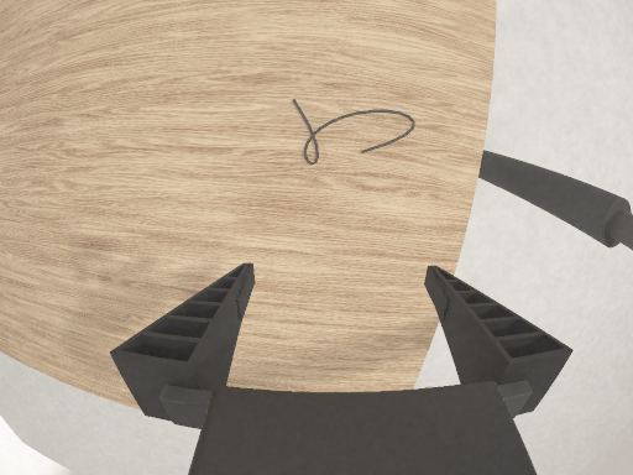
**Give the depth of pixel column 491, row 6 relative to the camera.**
Approximately 26.7 cm

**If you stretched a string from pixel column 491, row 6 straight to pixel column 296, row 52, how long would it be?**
Approximately 25.5 cm

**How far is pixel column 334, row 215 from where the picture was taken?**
Approximately 37.5 cm

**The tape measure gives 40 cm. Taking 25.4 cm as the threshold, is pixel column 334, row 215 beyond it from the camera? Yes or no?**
Yes

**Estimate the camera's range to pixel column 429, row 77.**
Approximately 33 cm

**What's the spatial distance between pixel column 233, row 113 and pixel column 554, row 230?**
Approximately 155.6 cm

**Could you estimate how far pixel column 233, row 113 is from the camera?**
Approximately 35.2 cm

